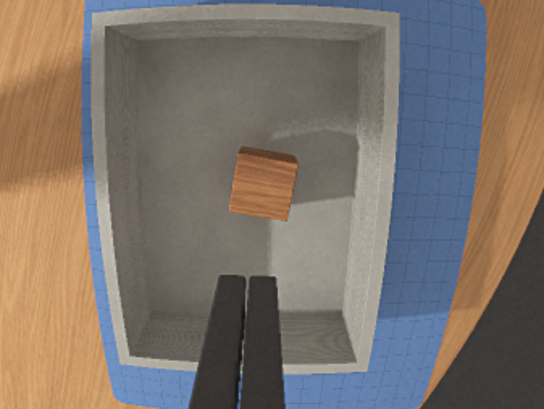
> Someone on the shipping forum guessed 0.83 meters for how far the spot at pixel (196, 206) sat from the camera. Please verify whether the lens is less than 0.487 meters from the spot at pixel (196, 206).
yes
